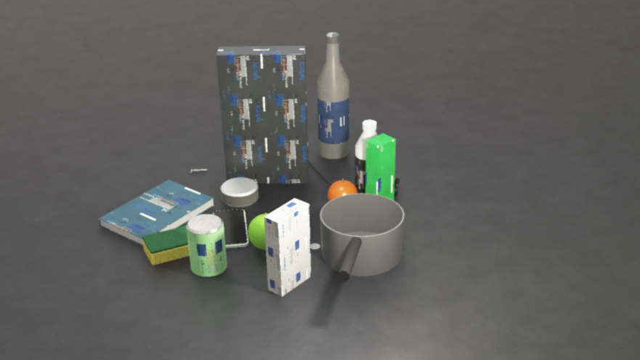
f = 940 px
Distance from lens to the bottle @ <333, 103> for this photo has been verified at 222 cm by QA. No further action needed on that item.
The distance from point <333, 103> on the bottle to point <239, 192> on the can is 33 cm.
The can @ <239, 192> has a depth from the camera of 211 cm.
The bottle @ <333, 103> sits 222 cm from the camera.
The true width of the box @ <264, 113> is 19 cm.
